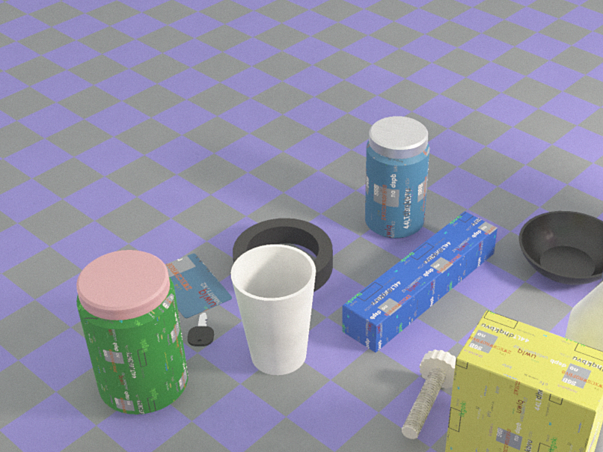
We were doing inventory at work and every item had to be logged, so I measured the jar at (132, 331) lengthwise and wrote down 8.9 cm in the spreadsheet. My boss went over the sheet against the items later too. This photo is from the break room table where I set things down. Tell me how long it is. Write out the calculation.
Physical span = 8.9 cm (as stated)
No estimate is needed, so the answer is 8.9 cm.
